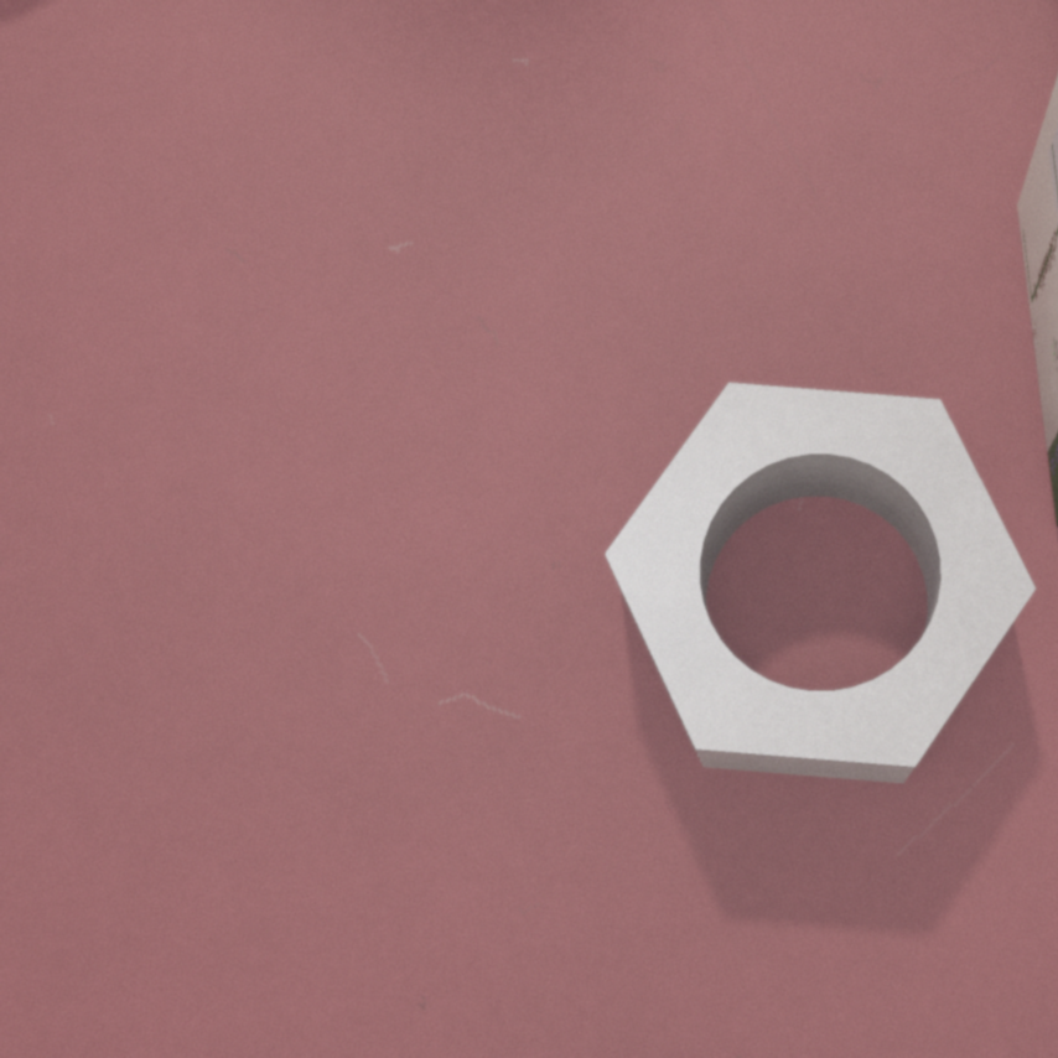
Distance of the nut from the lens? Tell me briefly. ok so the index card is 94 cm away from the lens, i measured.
The nut is at a depth of 22 cm.
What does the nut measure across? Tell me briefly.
The span of the nut from edge to edge is 3.8 cm.
